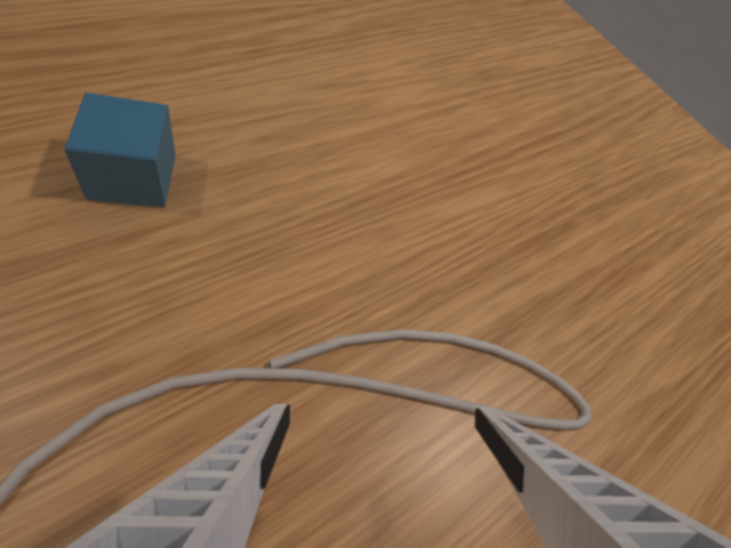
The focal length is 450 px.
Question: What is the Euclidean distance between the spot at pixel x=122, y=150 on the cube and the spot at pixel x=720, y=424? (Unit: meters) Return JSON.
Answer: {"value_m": 0.43}

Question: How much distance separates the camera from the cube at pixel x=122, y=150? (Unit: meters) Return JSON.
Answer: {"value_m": 0.251}

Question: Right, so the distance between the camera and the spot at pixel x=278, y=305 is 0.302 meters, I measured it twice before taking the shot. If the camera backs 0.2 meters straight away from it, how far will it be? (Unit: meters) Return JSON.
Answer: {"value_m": 0.502}

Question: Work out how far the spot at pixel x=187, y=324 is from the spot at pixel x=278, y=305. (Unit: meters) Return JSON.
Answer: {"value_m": 0.057}

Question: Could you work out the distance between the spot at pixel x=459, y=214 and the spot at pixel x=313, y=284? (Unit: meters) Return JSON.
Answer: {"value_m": 0.148}

